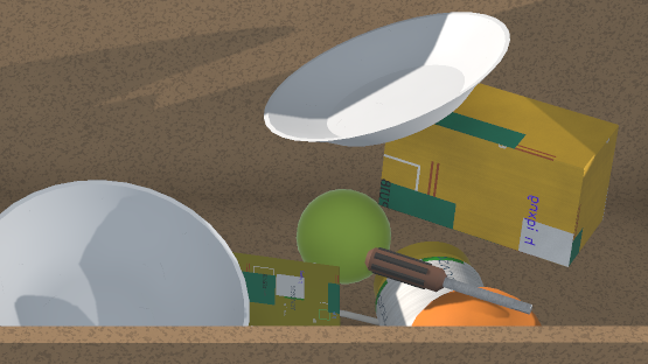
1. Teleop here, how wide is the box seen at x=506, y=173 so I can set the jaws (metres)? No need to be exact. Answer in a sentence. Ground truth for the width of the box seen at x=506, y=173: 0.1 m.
The answer is 0.1 m.
